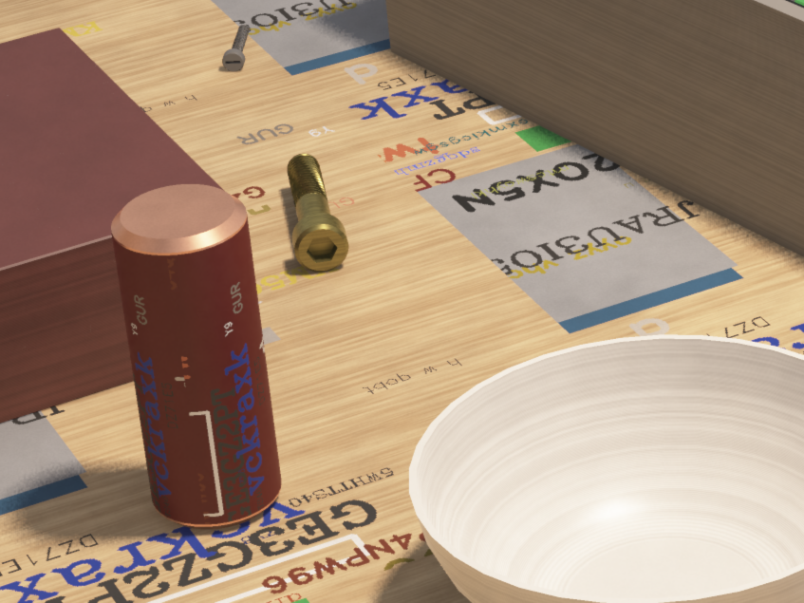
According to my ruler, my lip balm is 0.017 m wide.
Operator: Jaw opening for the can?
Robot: Close to 0.05 m.
